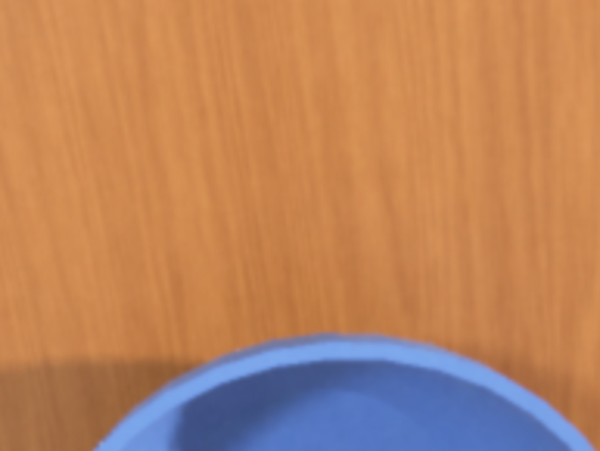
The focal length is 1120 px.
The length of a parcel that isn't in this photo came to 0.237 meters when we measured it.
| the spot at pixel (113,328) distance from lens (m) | 0.228 |
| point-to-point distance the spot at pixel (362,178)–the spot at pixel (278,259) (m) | 0.023 |
